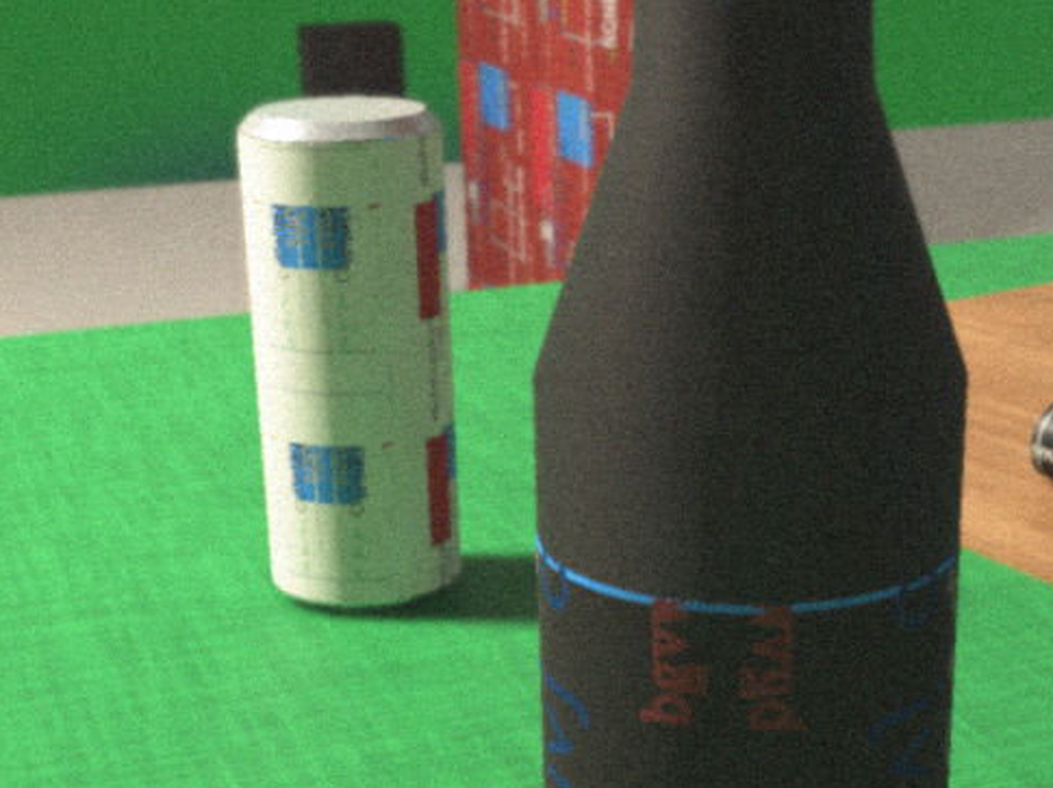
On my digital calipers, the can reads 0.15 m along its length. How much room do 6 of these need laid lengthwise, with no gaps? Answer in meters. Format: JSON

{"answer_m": 0.9}

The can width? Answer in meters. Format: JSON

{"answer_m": 0.057}

